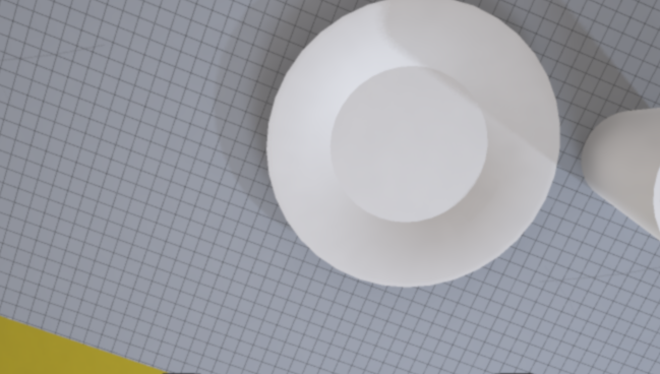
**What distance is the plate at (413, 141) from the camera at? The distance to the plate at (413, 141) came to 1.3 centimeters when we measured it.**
Roughly 28 centimeters. The 1.3 centimeters figure must have the wrong number or unit.

